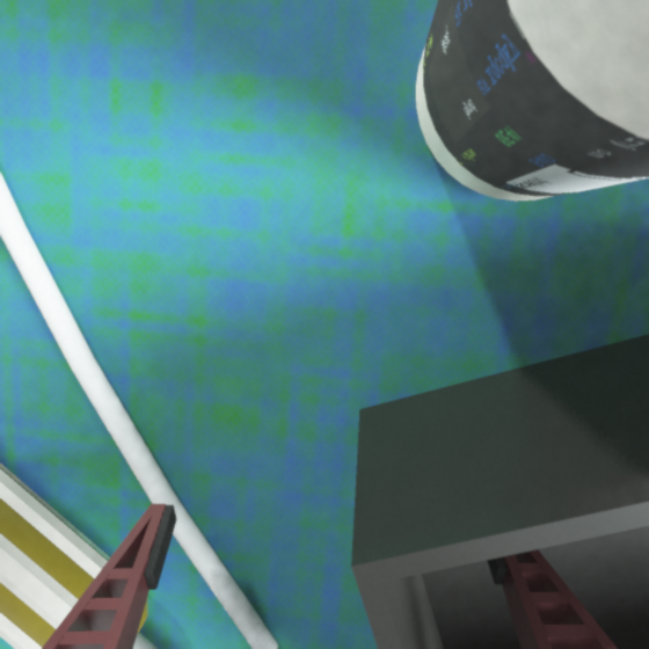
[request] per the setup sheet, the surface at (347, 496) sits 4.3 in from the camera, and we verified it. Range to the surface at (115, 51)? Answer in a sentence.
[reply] The surface at (115, 51) has a depth from the camera of 3.8 in.
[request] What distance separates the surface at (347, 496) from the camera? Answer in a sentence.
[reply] Along the camera's viewing axis, the surface at (347, 496) is 4.3 in out.
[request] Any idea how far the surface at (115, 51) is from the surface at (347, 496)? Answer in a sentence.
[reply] The vector from the surface at (115, 51) to the surface at (347, 496) has a length of 4 in.
